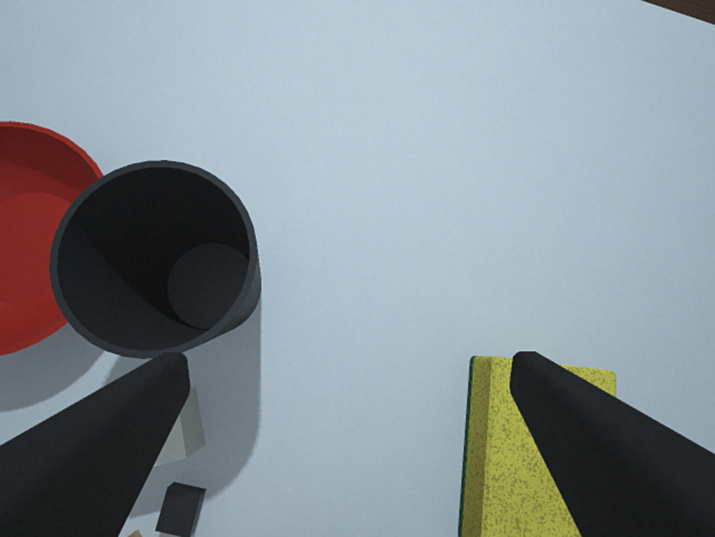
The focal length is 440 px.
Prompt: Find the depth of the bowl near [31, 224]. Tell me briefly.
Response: The bowl near [31, 224] sits about 255 mm away.

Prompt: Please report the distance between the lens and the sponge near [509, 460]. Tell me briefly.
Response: It's 211 mm away.

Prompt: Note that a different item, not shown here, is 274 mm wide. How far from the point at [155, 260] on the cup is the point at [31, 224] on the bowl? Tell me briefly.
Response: My estimate is 85 mm.

